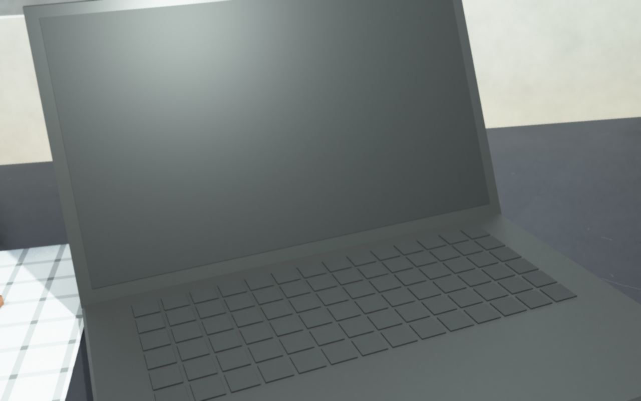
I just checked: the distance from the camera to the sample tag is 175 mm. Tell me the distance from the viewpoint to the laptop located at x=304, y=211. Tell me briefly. 497 mm from the camera.
